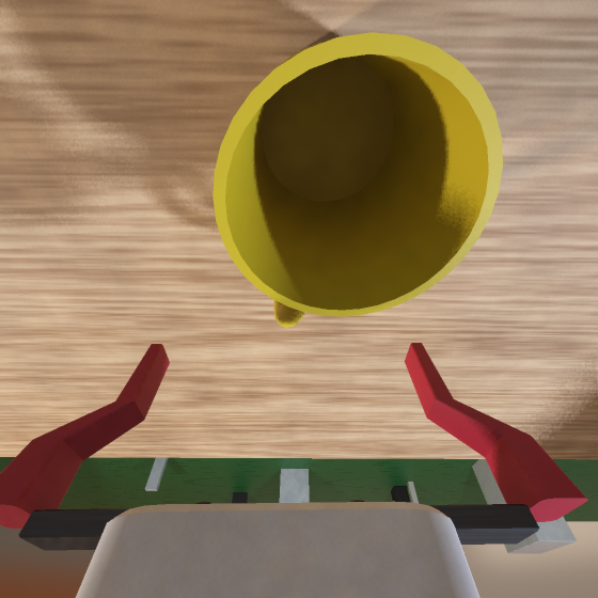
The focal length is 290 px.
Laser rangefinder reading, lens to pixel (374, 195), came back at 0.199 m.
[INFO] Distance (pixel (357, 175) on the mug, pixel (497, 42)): 0.104 m
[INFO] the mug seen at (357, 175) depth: 0.214 m
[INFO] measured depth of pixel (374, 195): 0.199 m
